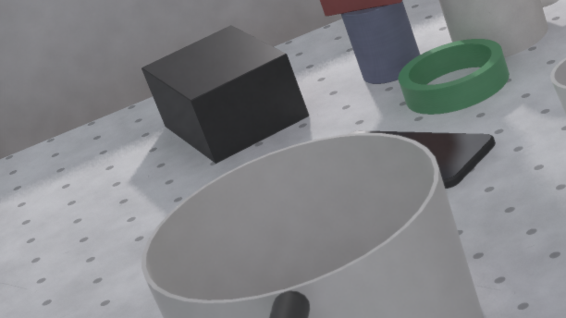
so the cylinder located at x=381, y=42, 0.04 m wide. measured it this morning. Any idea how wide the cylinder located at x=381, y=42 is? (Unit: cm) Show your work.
Real size = 4.0 cm (given)
Answer: 4.0 cm
